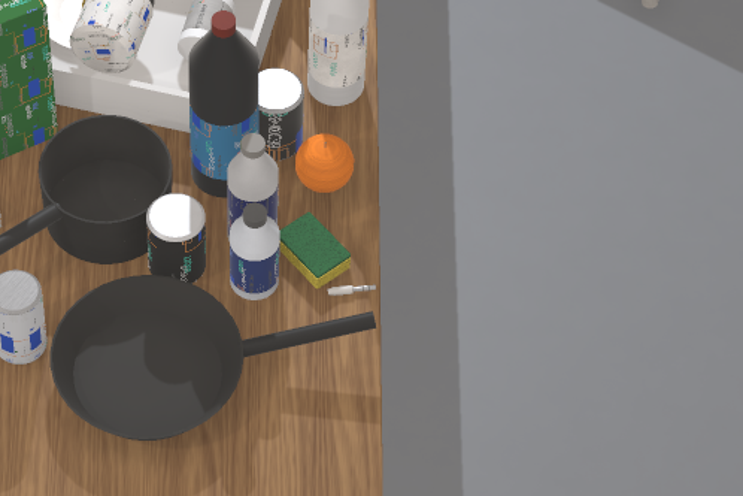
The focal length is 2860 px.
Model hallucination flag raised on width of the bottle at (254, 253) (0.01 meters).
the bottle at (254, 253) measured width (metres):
0.06
